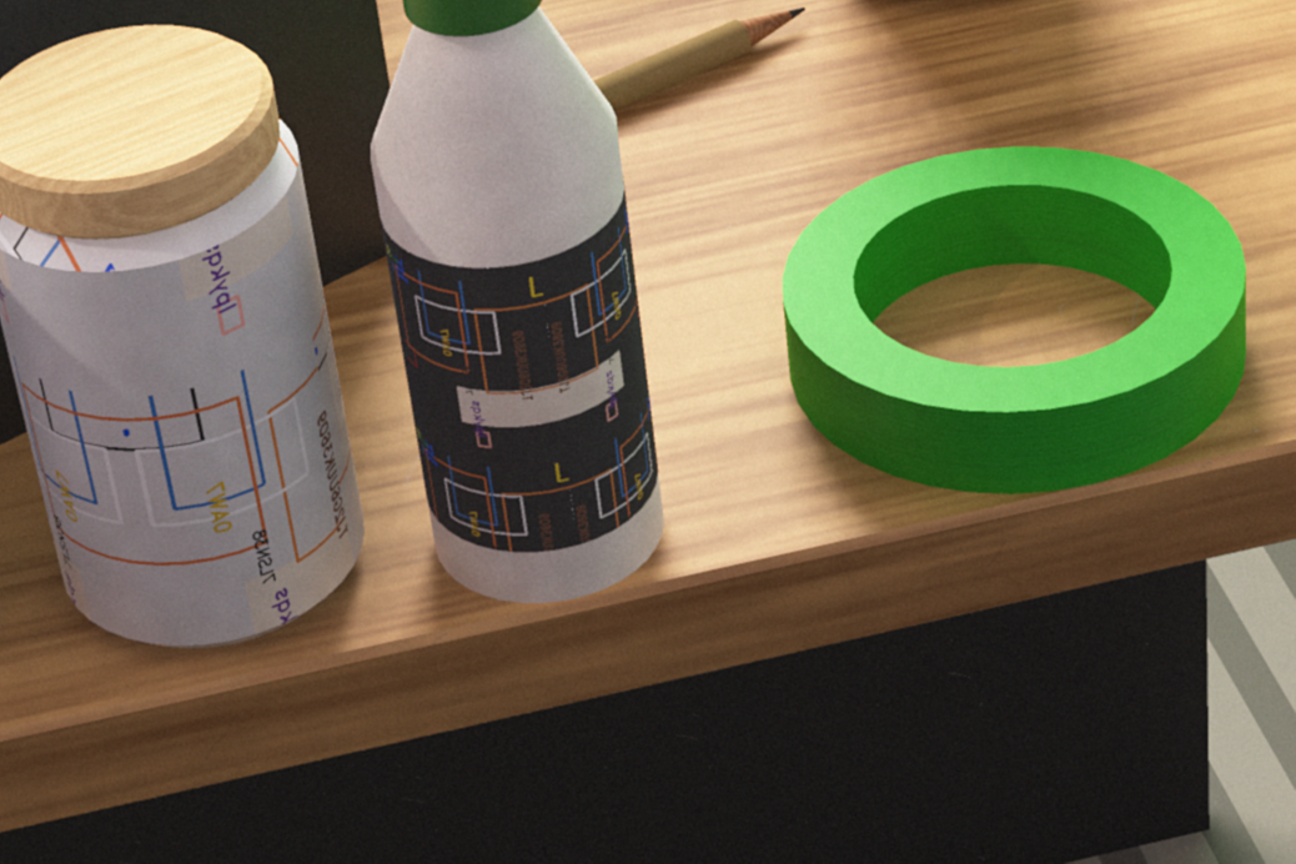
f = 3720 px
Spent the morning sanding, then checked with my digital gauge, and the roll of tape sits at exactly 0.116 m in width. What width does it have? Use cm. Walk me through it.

Real size = 11.6 cm (your figure)
No estimate is needed, so the answer is 11.6 cm.
